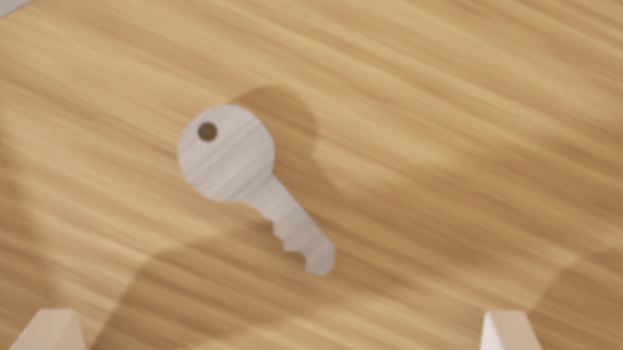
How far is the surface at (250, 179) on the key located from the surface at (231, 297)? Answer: approx. 0.025 m
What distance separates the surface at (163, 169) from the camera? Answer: approx. 0.118 m
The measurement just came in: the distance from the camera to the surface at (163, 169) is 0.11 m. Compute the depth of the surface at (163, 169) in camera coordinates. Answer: 0.11 m
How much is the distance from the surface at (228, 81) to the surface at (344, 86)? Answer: approx. 0.022 m
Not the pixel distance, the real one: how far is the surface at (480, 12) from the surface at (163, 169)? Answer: approx. 0.065 m
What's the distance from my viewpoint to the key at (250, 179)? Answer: approx. 0.106 m
